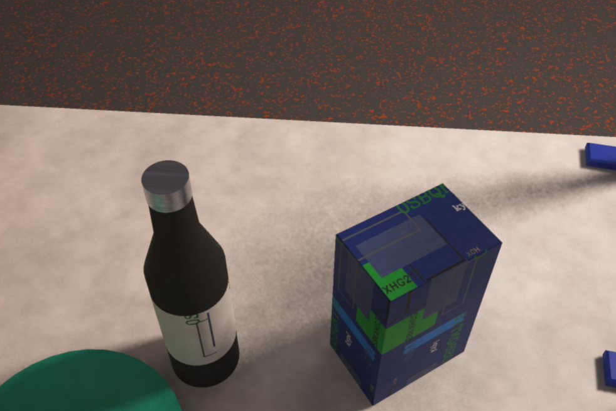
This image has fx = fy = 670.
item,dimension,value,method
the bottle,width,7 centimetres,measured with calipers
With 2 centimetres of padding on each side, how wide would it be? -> 11 centimetres
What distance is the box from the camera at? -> 55.3 centimetres
